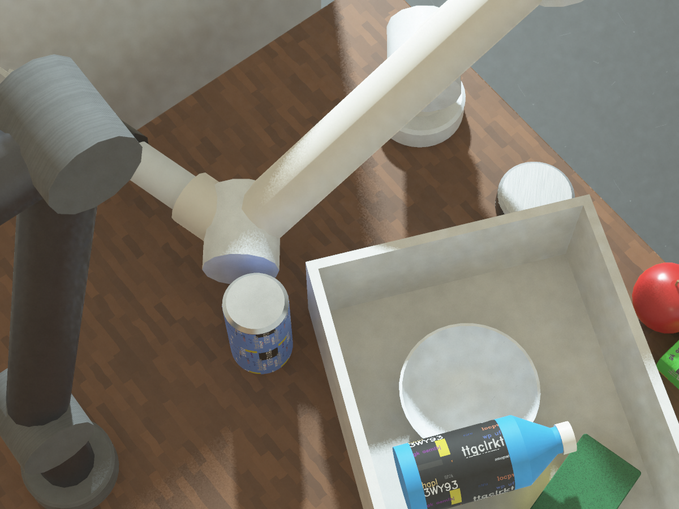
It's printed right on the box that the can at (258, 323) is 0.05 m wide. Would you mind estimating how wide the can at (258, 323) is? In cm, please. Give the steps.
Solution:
Real size = 5.0 cm (as stated)
There's nothing to calculate: the width is 5.0 cm.
